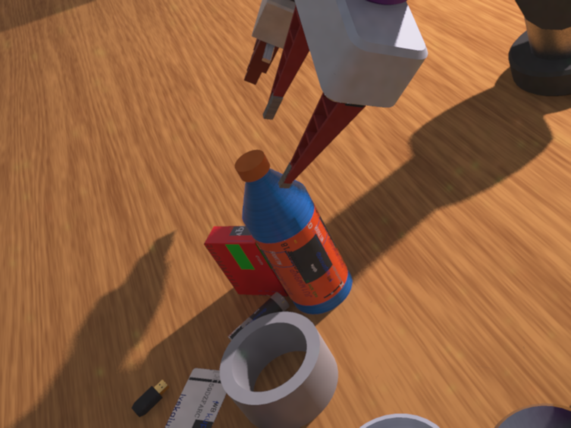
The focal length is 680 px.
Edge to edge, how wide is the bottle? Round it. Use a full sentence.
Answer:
For the bottle, the width is 7 cm.
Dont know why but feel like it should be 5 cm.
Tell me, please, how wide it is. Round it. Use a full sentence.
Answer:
The span of the bottle from edge to edge is 7 cm.
